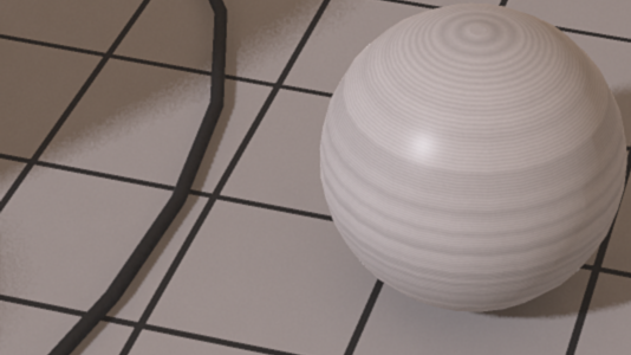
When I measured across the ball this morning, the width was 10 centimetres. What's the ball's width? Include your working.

Real size = 10.0 cm (your figure)
There's nothing to calculate: the width is 10.0 cm.
